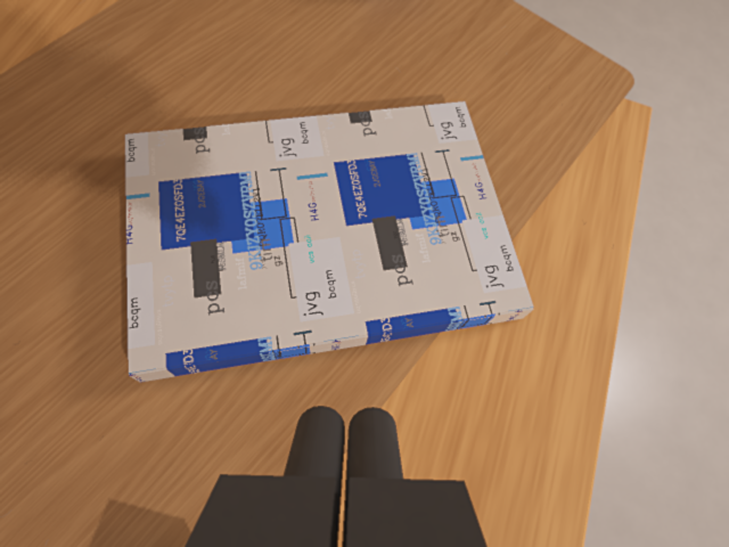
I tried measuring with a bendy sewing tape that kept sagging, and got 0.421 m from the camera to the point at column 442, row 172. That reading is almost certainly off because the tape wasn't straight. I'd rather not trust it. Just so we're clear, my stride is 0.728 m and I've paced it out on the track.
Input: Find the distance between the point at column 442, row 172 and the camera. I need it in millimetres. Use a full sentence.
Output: In camera coordinates, the point at column 442, row 172 has a depth of 314 mm.
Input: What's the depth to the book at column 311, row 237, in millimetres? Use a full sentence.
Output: The camera sees the book at column 311, row 237 at a depth of 289 mm.
